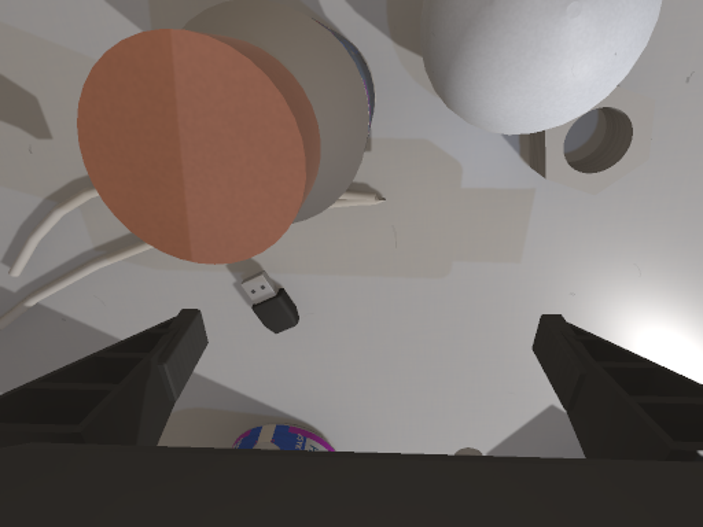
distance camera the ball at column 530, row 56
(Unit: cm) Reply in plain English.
Looks like 8.5cm.
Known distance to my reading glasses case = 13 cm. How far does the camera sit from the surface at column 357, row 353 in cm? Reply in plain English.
Close to 19.7cm.
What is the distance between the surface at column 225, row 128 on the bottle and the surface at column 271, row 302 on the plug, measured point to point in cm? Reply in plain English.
They're about 13.3cm apart.
